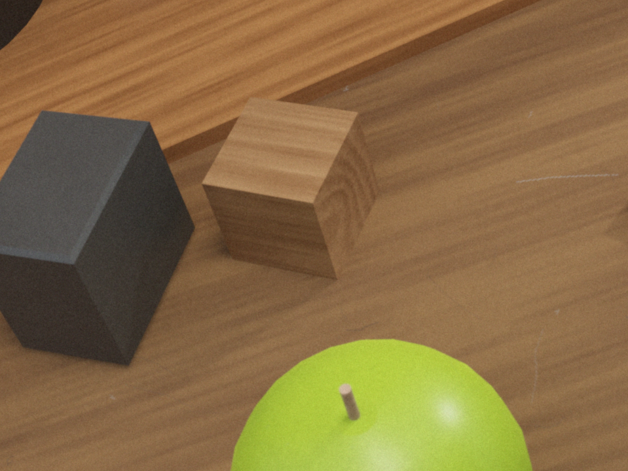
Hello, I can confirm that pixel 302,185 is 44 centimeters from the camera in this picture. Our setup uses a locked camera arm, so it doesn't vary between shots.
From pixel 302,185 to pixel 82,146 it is 7 centimeters.
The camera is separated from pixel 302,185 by 44 centimeters.
